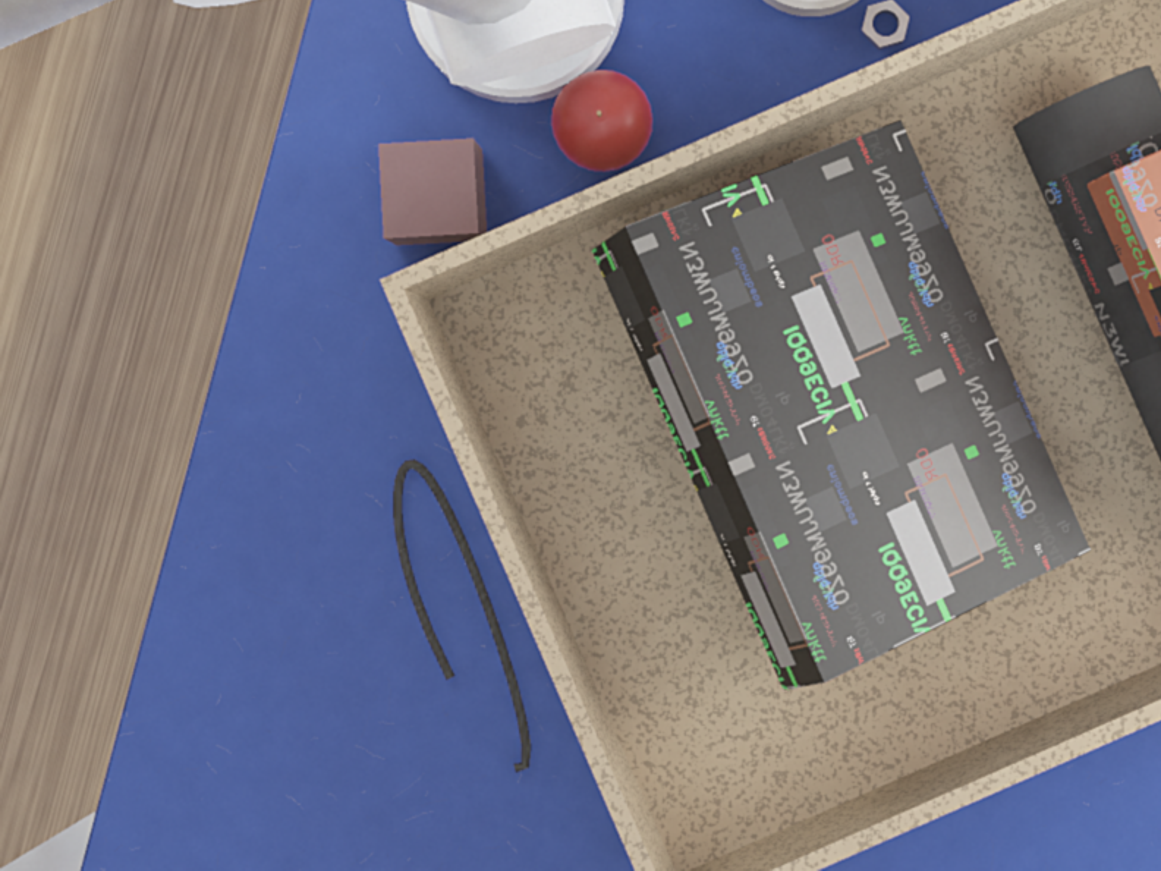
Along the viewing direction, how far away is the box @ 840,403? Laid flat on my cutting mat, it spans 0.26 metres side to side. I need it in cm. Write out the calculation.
True size: about 26.0 cm (as stated)
Endpoints: (687, 471), (996, 336)
Size in pixels = sqrt((996 - 687)^2 + (471 - 336)^2) = 337 px
Focal length: about 2480 px
Depth = focal length * true size / size in pixels = 2480 * 26.0 / 337 = 191.3 cm
